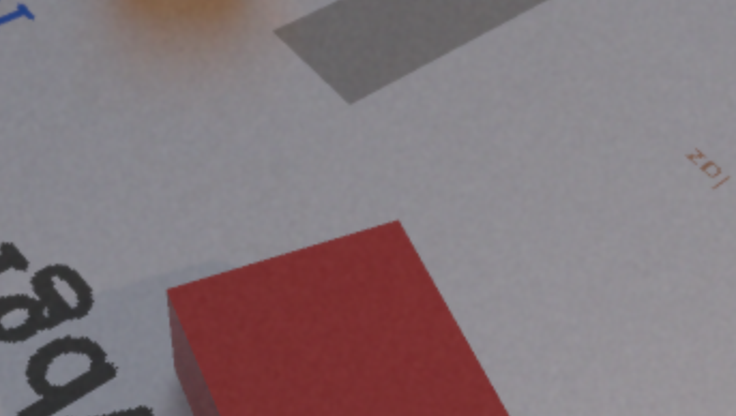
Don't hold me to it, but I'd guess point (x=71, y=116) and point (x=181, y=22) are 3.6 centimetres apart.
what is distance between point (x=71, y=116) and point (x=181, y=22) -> The 3D distance between point (x=71, y=116) and point (x=181, y=22) comes to 3.9 centimetres.
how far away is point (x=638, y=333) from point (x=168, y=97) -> Straight-line distance, point (x=168, y=97) to point (x=638, y=333): 12.1 centimetres.
